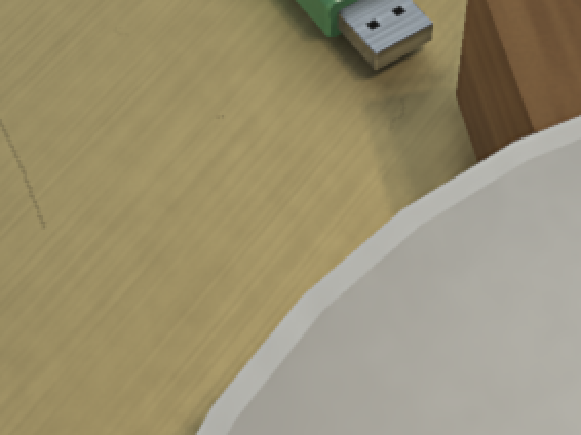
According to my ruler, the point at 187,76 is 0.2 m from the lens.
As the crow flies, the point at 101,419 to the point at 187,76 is 0.066 m.
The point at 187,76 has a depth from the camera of 0.2 m.
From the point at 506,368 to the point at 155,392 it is 0.054 m.
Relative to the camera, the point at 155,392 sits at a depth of 0.168 m.
